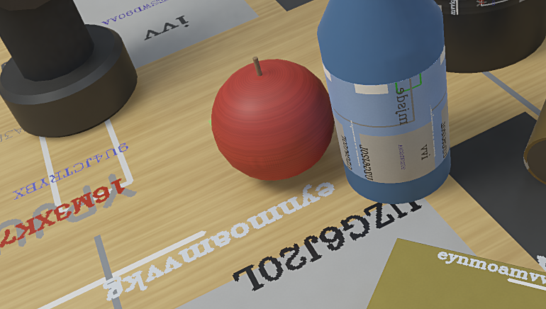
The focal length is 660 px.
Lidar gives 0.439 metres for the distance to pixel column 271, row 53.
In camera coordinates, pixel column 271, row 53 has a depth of 0.439 metres.
